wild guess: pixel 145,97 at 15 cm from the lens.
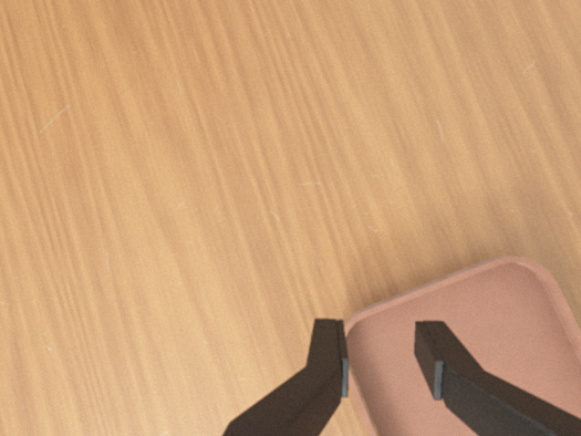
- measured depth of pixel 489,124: 18 cm
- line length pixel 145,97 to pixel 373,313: 13 cm
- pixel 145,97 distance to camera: 20 cm
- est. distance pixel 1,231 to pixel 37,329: 5 cm
